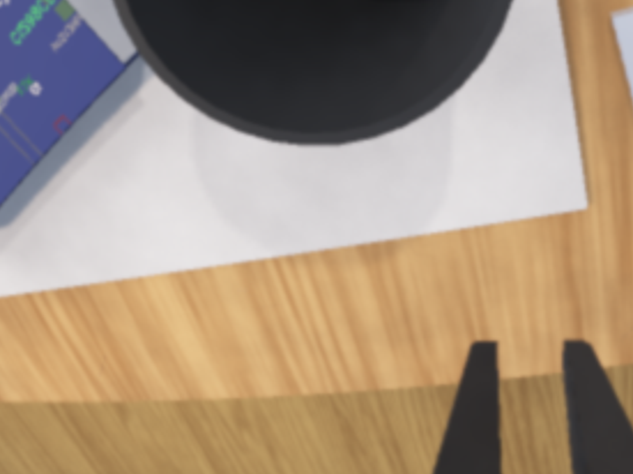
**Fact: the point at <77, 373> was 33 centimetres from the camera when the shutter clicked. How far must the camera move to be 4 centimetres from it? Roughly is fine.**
It works out to 29 centimetres.

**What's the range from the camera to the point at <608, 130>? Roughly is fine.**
The scene depth at the point at <608, 130> is 21 centimetres.

